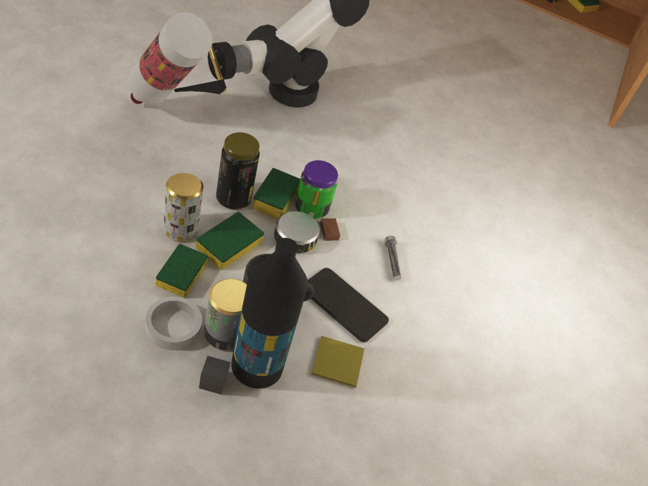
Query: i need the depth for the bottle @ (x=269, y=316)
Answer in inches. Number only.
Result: 43.9
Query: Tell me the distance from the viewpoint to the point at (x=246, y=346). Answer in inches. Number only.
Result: 47
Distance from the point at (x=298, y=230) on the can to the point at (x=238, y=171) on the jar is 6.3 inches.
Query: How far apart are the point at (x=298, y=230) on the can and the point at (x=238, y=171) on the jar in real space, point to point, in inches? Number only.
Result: 6.3
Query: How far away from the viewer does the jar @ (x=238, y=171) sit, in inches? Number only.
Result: 56.4
